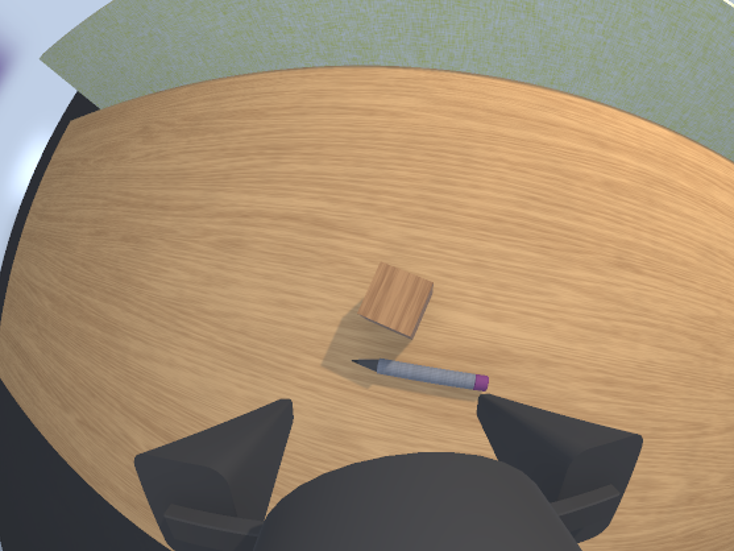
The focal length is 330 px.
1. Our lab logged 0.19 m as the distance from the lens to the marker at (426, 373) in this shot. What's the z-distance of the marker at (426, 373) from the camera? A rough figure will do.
0.19 m.
